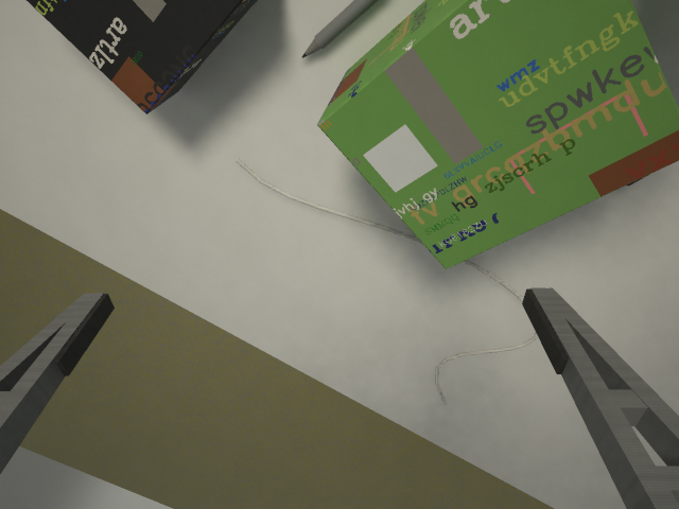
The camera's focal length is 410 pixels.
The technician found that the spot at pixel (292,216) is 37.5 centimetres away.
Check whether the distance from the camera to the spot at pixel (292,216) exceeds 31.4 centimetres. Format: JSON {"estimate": true}
